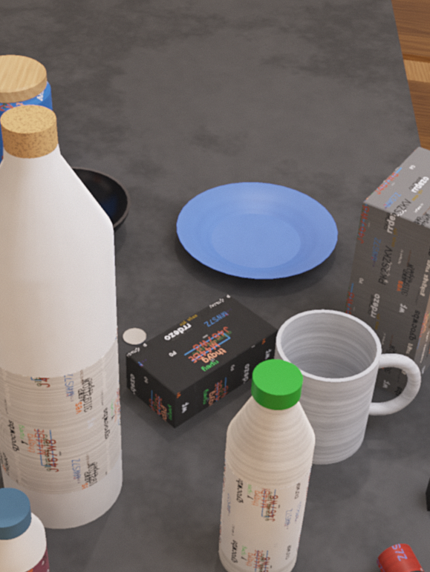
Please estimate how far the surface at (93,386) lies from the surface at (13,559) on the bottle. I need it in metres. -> 0.117 metres
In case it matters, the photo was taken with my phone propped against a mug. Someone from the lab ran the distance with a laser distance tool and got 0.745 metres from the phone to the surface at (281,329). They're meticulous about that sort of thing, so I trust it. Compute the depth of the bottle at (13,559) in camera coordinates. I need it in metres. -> 0.6 metres
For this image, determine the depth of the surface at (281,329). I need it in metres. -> 0.745 metres
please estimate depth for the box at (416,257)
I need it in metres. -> 0.735 metres
